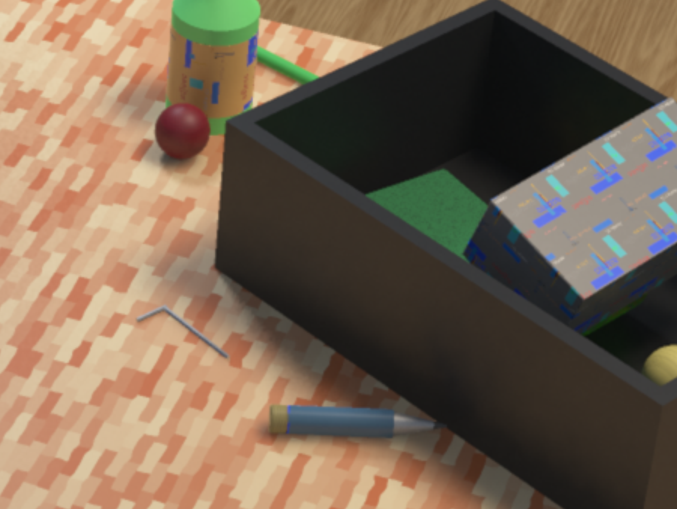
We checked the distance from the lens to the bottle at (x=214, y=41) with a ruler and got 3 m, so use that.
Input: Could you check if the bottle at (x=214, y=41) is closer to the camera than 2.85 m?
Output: No
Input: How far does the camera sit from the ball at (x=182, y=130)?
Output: 2.99 m
